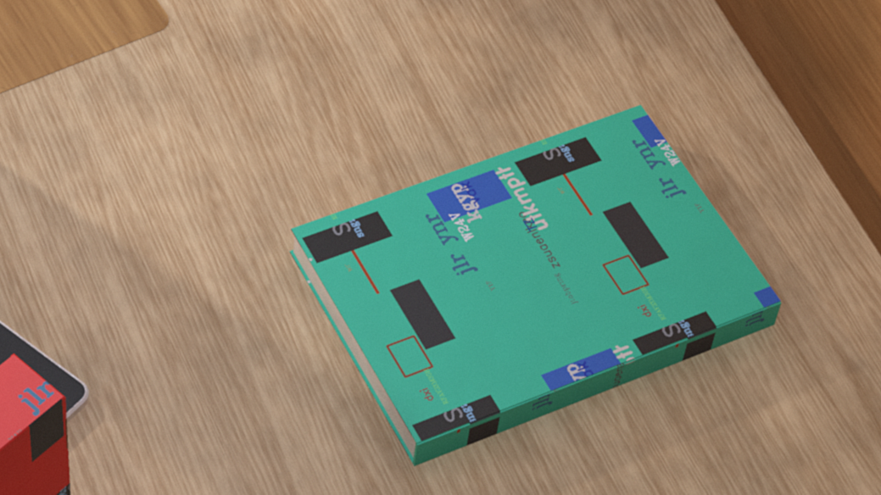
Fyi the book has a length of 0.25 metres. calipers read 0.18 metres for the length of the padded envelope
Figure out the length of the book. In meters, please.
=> 0.25 metres
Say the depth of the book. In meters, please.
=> approx. 1.55 metres
